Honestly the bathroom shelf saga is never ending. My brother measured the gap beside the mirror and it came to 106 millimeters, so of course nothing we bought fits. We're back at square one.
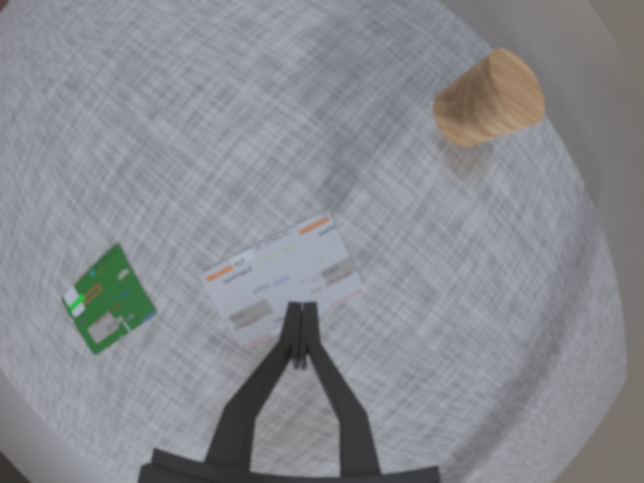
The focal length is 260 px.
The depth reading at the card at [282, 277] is 149 millimeters.
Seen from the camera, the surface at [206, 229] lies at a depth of 143 millimeters.
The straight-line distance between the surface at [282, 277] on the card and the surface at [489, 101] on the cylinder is 151 millimeters.
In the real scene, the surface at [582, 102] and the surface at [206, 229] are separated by 2153 millimeters, point to point.
